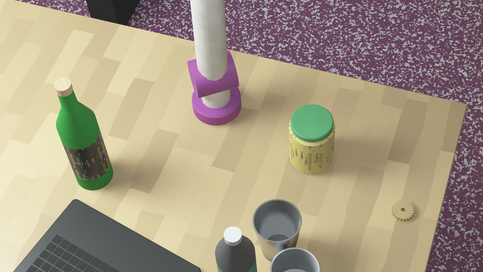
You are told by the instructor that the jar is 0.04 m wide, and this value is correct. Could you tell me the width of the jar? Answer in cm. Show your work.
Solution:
Physical span = 4.0 cm (your figure)
So the width is 4.0 cm.
